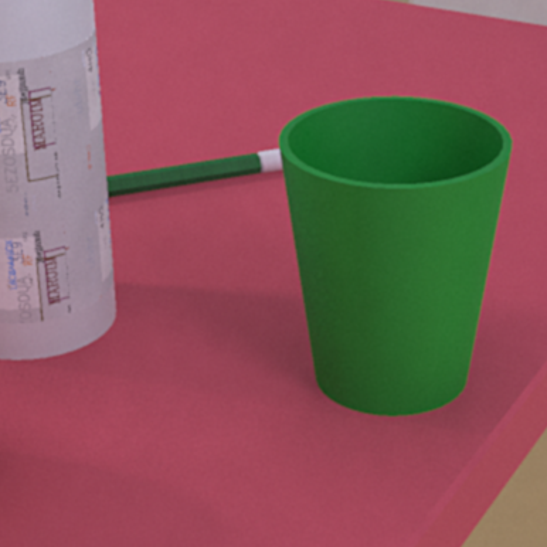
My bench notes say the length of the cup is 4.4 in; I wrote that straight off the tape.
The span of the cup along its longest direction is 4.4 in.
